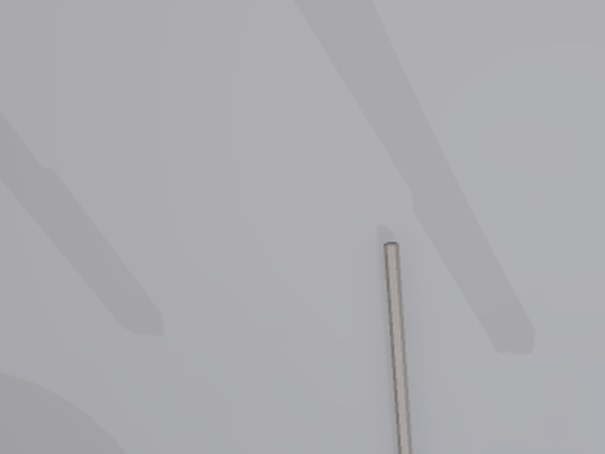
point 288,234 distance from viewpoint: 167 millimeters
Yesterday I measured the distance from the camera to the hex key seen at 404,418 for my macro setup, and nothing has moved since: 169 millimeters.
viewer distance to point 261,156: 165 millimeters
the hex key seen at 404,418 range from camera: 169 millimeters
